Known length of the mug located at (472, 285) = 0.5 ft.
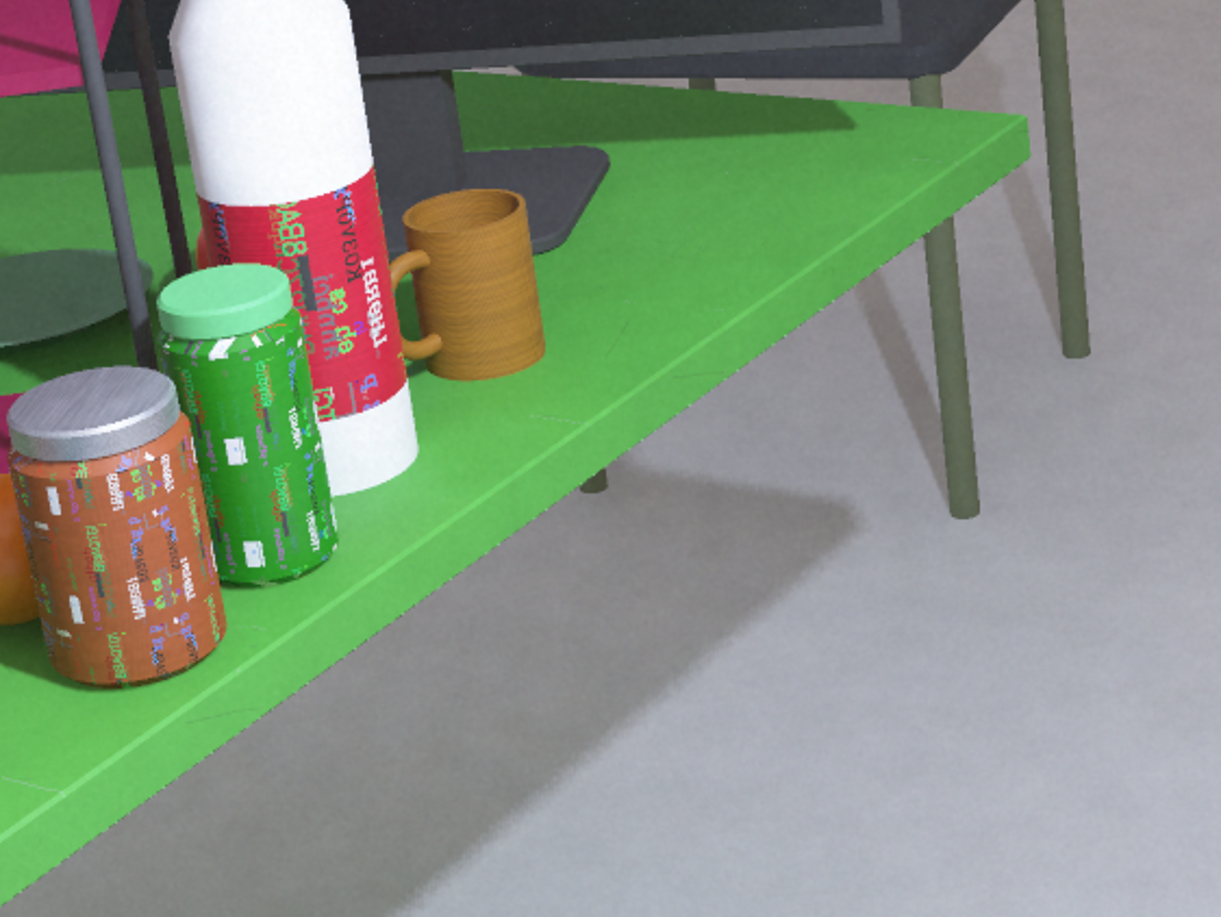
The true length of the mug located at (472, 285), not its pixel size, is 0.5 ft.
